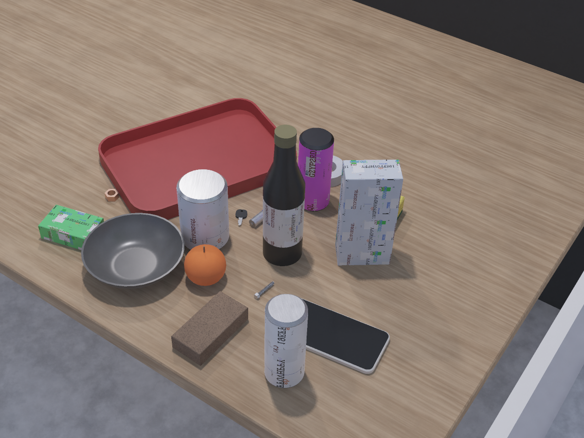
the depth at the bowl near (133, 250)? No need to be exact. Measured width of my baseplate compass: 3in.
49in
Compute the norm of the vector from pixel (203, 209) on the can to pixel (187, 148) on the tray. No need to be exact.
11in
